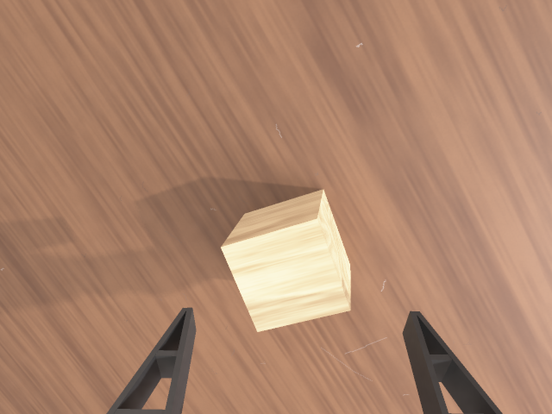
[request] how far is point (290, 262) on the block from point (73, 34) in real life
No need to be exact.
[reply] 13 centimeters.
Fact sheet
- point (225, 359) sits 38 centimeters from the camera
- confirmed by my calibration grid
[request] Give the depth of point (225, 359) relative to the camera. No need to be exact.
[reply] 38 centimeters.
